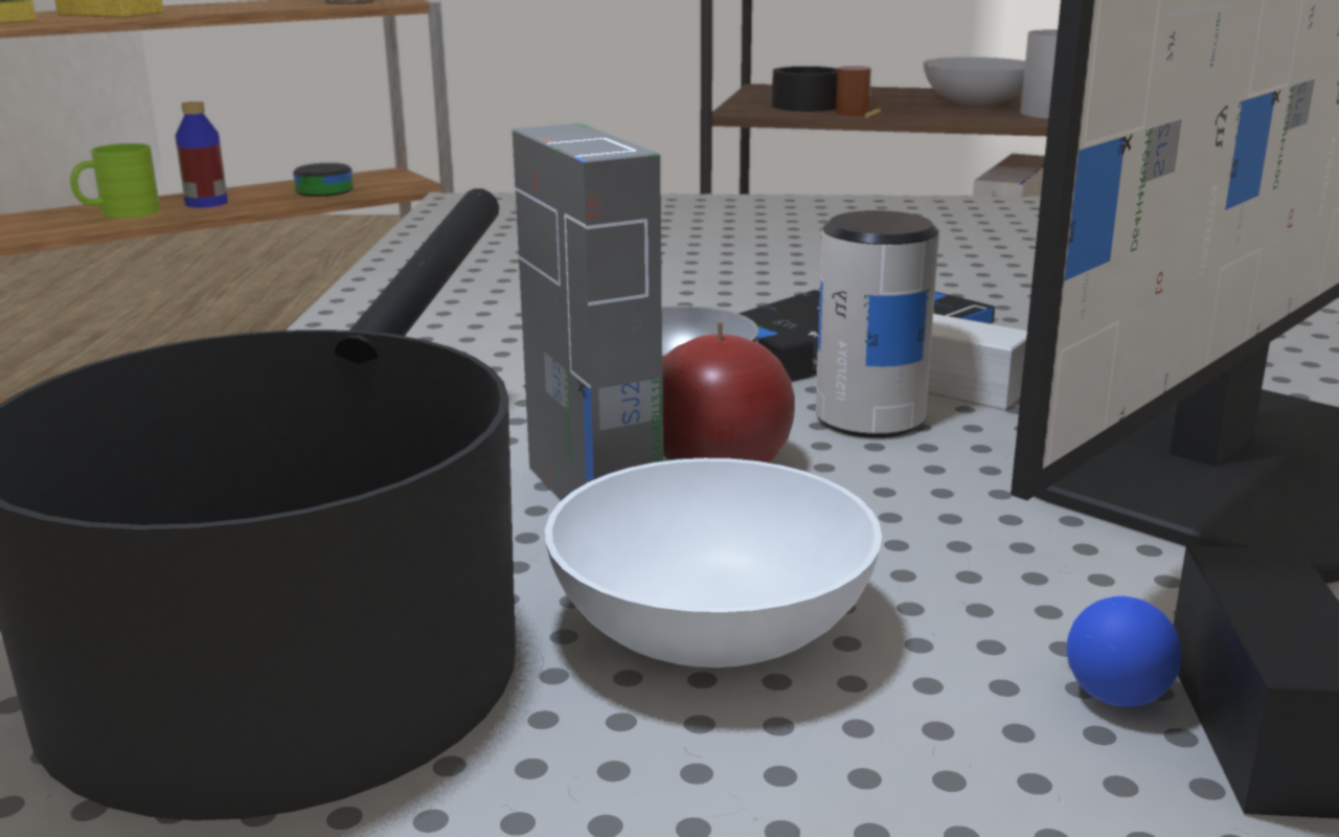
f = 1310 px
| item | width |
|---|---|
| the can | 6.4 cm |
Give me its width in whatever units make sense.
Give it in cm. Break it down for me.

Real size ≈ 6.4 cm (from the question)
No estimate is needed, so the answer is 6.4 cm.
